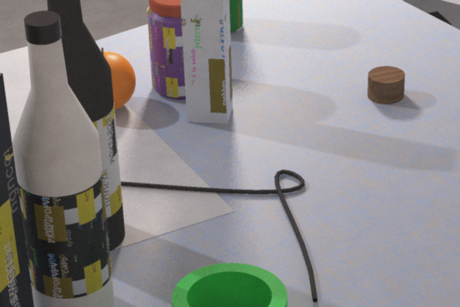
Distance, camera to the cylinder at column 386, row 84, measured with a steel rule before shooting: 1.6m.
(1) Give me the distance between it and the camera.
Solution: 1.6m
